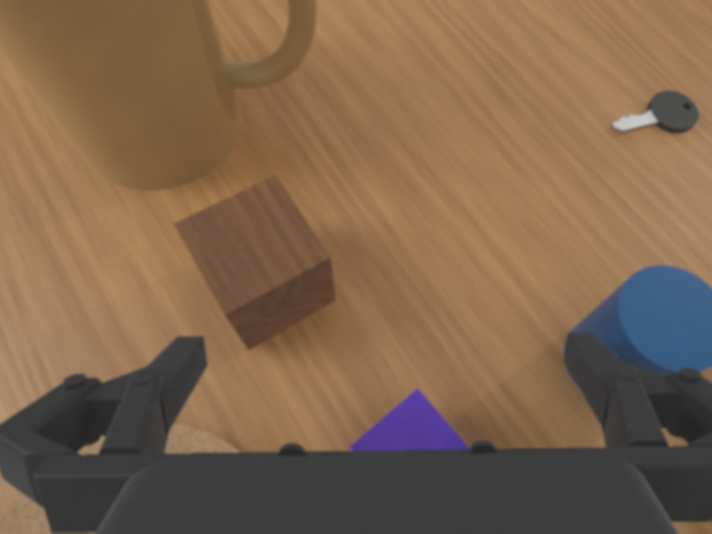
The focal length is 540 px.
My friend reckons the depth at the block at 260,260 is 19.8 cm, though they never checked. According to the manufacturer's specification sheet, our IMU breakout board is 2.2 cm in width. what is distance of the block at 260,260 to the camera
It's roughly 16.9 cm from the lens.

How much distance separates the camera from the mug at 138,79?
Maybe 17.4 cm.

